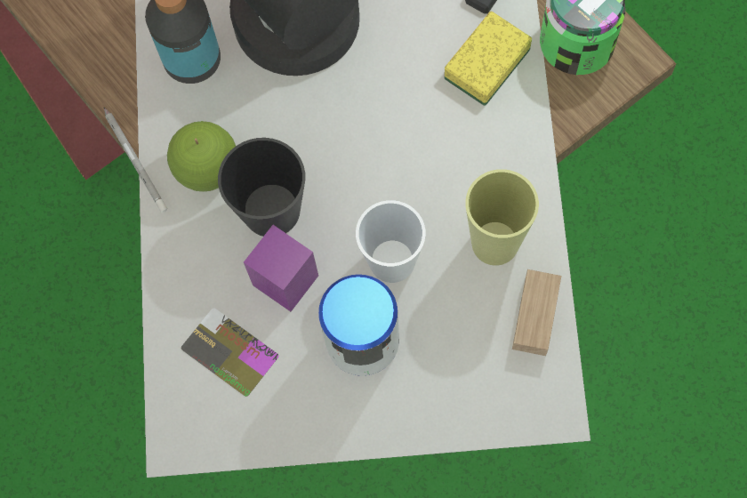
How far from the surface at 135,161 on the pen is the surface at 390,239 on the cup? 28 cm
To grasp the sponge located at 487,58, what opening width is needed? 6 cm
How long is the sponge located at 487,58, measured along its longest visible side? 9 cm
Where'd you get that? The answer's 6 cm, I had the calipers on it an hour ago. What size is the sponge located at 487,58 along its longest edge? 6 cm
